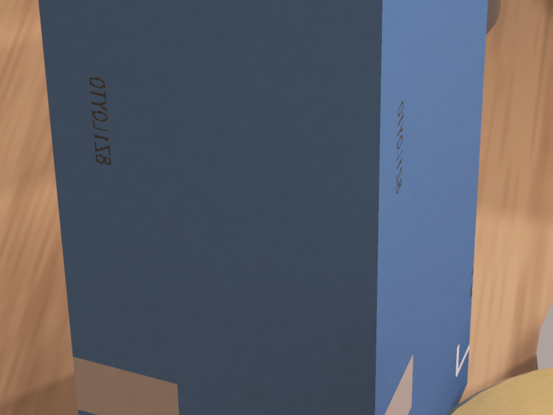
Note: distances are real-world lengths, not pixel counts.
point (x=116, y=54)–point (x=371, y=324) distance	8cm.
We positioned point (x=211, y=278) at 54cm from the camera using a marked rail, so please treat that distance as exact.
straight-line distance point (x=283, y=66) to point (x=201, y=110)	2.4cm.
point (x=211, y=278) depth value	54cm.
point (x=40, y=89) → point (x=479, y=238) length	14.2cm.
